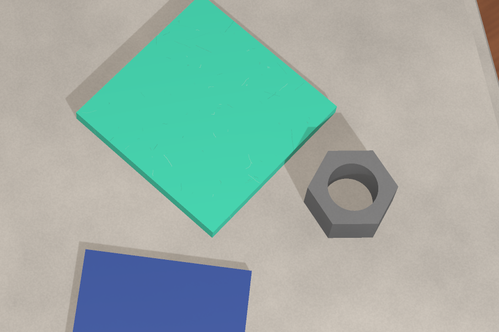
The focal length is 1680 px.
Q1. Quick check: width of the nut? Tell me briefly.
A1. Roughly 1.3 inches.

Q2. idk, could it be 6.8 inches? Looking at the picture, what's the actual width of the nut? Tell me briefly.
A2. I'd say 1.3 inches.

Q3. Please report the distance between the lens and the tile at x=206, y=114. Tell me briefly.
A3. About 27.9 inches from the camera.

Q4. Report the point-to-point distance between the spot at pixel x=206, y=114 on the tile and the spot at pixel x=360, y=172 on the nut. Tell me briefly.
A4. 2.7 inches or so.

